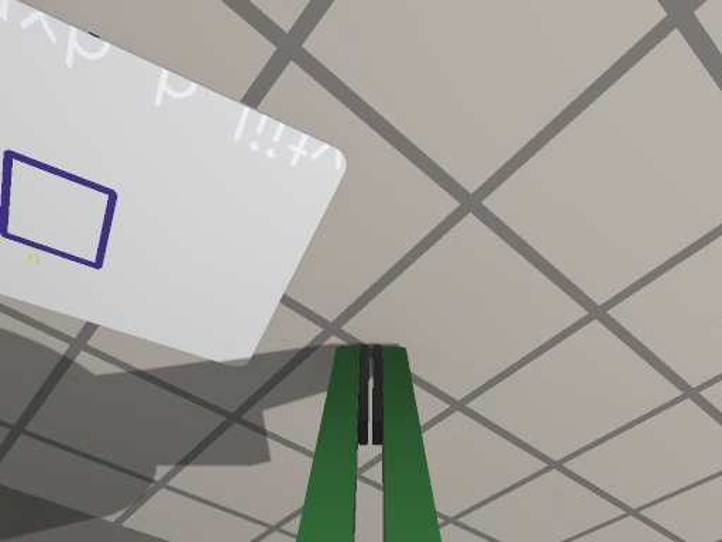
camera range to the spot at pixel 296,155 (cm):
8
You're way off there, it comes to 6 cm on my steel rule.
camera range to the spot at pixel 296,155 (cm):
6
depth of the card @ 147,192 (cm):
6
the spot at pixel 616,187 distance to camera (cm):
6
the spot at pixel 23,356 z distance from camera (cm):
8
